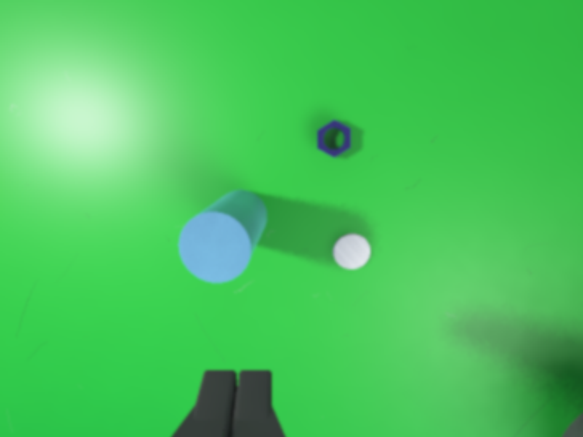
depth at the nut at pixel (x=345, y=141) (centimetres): 20
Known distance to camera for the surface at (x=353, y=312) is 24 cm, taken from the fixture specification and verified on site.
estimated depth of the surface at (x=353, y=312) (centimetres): 24
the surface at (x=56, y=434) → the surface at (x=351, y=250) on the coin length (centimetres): 26
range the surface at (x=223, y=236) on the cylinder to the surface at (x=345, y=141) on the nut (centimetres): 9
